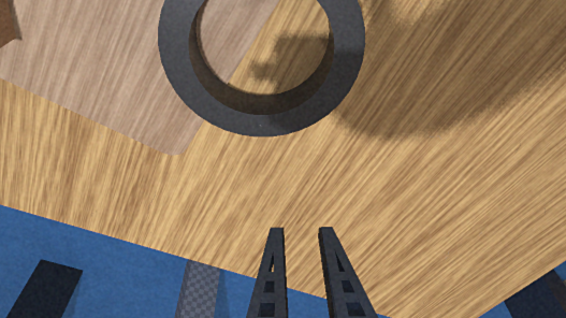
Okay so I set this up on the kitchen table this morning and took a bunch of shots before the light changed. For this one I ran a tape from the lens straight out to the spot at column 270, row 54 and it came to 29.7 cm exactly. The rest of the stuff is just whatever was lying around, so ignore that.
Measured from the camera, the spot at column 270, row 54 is 29.7 cm away.
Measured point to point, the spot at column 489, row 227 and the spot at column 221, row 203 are 29.5 cm apart.
